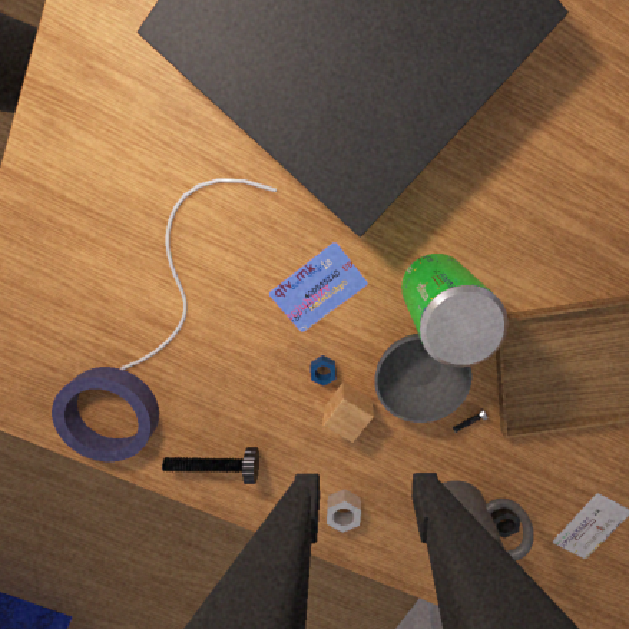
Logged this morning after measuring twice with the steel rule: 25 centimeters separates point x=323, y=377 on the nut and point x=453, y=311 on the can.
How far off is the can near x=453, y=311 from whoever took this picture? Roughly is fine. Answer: It's 42 centimeters away.
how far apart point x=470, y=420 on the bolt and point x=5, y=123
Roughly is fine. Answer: It comes to 190 centimeters.
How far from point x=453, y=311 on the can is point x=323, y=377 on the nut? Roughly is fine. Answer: 25 centimeters
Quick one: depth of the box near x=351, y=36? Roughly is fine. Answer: The camera is 42 centimeters from the box near x=351, y=36.
